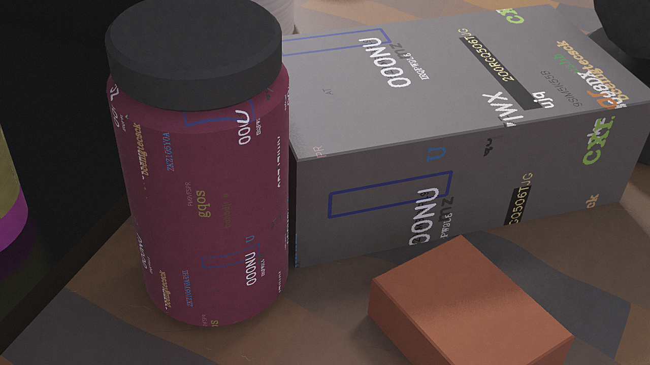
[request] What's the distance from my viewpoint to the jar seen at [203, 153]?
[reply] 219 millimetres.
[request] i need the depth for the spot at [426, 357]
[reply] 261 millimetres.
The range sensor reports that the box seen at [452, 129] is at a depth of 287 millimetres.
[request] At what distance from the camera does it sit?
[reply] 287 millimetres.
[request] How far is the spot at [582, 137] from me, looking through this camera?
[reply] 310 millimetres.
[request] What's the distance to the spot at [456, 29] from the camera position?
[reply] 352 millimetres.
